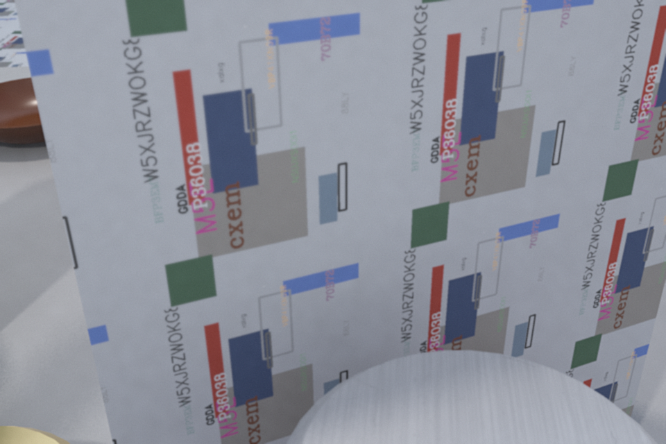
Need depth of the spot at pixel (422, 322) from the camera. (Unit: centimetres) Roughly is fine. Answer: 20 cm.
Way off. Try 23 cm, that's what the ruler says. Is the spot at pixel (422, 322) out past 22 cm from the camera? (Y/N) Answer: Y.
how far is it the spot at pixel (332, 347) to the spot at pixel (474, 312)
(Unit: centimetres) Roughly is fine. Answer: 5 cm.
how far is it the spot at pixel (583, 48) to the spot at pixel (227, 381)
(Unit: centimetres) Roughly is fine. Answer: 14 cm.
